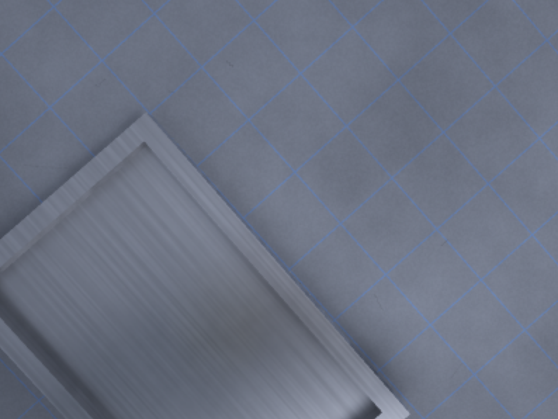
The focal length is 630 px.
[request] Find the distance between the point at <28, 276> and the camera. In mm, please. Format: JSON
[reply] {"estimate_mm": 215}
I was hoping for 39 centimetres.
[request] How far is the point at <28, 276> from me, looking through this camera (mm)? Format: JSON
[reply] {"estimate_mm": 215}
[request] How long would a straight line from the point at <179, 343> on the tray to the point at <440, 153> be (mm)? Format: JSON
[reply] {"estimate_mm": 109}
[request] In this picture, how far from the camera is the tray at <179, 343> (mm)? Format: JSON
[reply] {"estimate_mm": 214}
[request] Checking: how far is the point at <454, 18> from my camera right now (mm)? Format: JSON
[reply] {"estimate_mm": 213}
